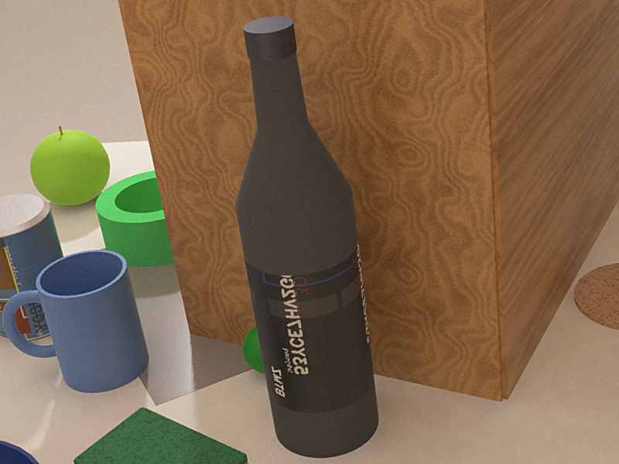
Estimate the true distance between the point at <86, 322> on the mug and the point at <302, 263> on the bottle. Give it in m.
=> 0.225 metres
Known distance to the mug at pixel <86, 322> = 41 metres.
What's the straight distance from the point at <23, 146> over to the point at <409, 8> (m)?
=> 2.474 metres
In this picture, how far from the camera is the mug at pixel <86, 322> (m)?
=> Roughly 0.8 metres. The 41 metres figure must have the wrong number or unit.
